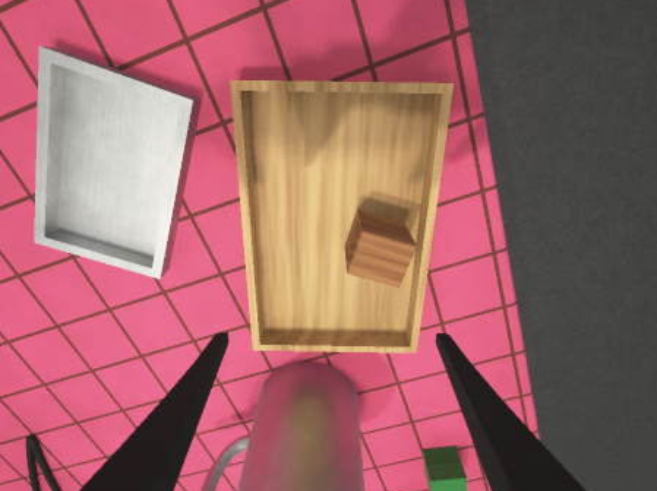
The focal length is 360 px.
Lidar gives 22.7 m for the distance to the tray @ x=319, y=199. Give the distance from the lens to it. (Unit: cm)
About 22.7 centimetres, going by the photo. Is 22.7 m a typo?
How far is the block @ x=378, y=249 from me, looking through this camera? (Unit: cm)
19.6 centimetres.
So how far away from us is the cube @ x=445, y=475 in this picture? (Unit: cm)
29.7 centimetres.
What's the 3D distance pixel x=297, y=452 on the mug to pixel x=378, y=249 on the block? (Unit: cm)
12.9 centimetres.
